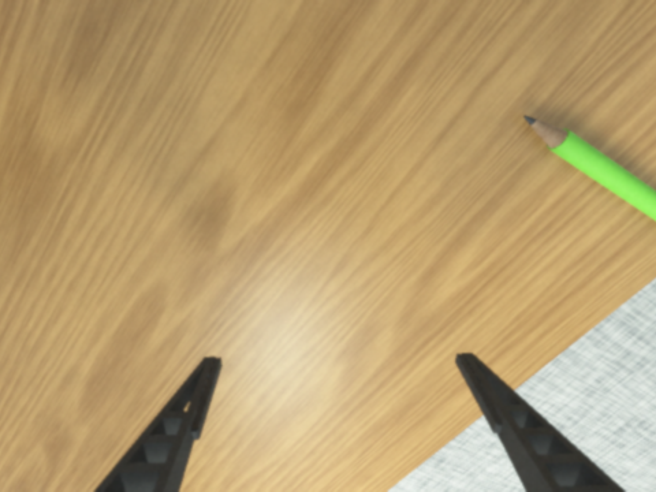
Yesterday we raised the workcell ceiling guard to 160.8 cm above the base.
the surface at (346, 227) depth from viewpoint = 14.5 cm.
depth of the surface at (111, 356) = 16.2 cm.
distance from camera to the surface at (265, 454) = 19.7 cm.
